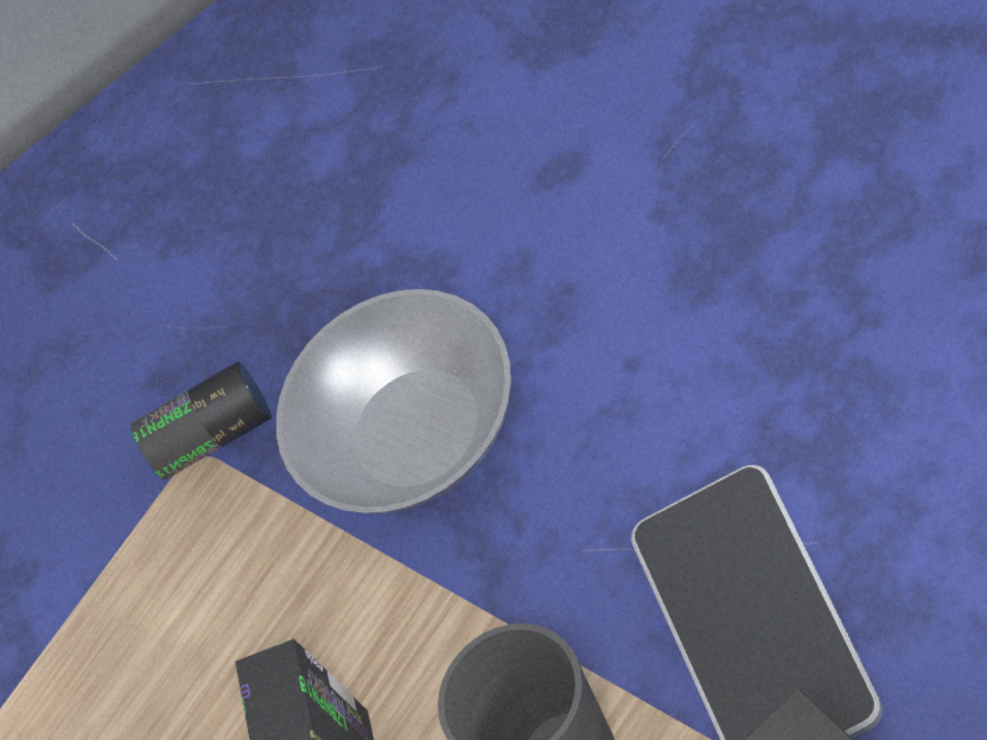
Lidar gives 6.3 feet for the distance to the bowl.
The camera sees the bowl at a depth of 6.3 feet.
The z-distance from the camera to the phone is 5.8 feet.
